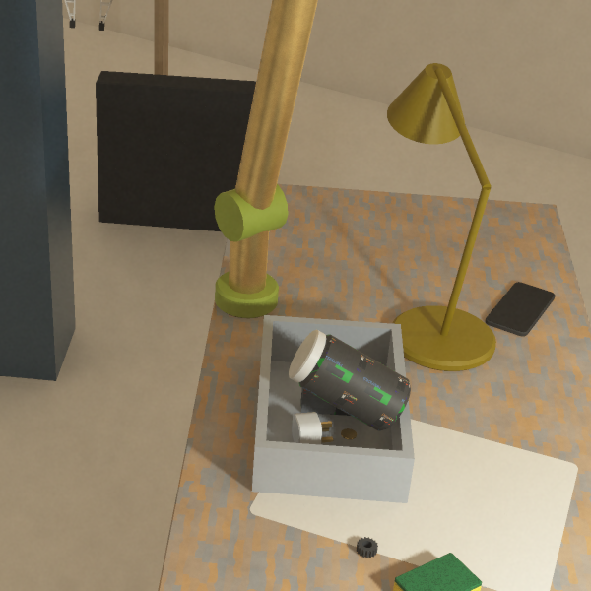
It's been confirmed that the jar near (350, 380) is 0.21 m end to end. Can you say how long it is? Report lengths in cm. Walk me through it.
Real span = 21.0 cm (as stated)
No estimate is needed, so the answer is 21.0 cm.
